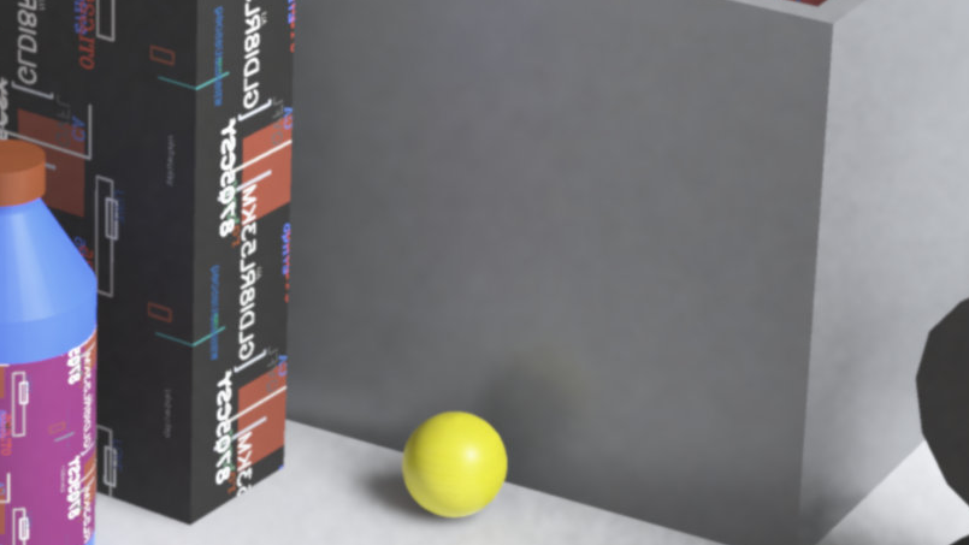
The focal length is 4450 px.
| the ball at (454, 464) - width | 0.04 metres. |
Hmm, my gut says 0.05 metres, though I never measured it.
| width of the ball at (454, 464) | 0.04 metres. |
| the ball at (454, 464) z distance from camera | 1.67 metres. |
